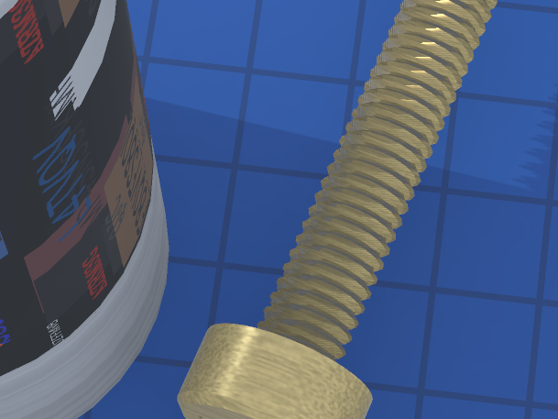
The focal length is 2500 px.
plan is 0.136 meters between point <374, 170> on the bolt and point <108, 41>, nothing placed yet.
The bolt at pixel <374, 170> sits 0.429 meters from the camera.
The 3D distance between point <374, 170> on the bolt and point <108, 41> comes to 0.096 meters.
